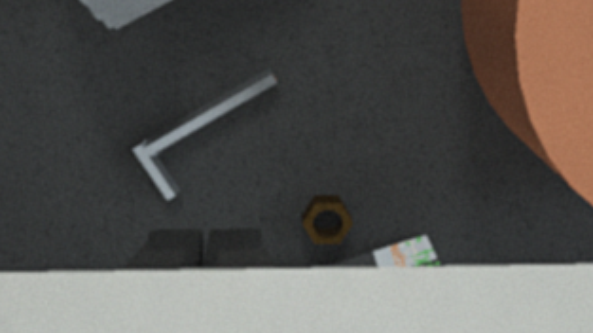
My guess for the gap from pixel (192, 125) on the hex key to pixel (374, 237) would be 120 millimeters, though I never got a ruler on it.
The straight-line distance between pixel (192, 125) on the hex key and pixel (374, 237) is 65 millimeters.
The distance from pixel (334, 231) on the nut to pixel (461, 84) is 57 millimeters.
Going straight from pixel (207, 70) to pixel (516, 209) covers 101 millimeters.
